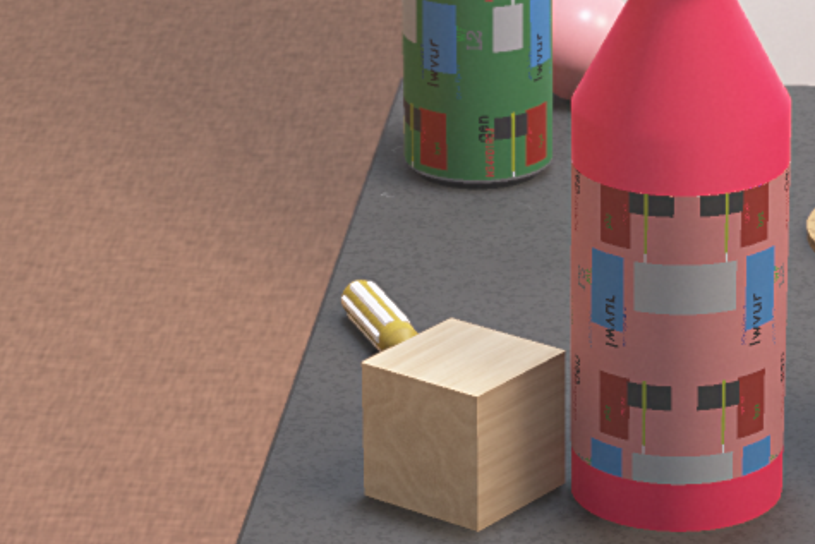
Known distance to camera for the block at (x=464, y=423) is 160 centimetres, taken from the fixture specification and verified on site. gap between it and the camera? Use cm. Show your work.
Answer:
Depth = 160.0 cm (from the question)
Answer: 160.0 cm
